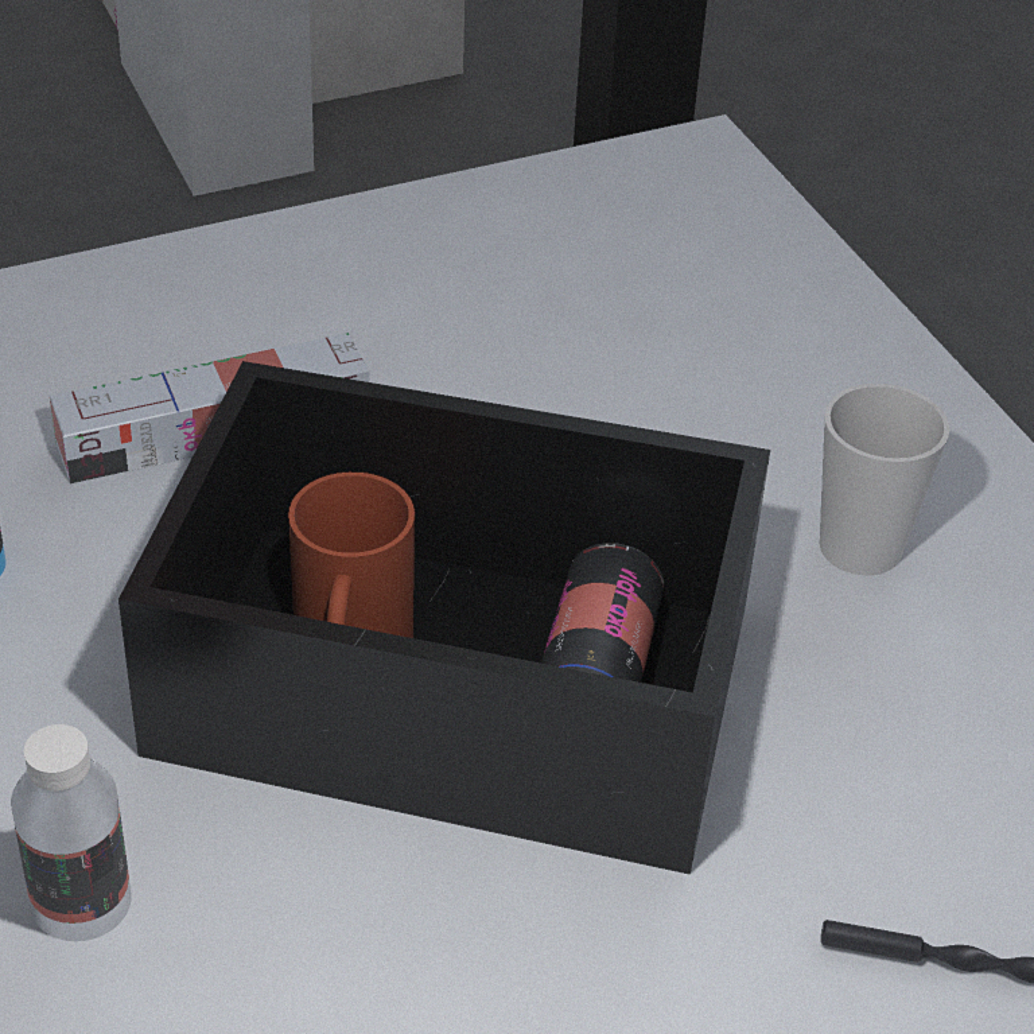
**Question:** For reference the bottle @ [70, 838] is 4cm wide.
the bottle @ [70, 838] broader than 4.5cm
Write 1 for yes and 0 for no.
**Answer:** 0

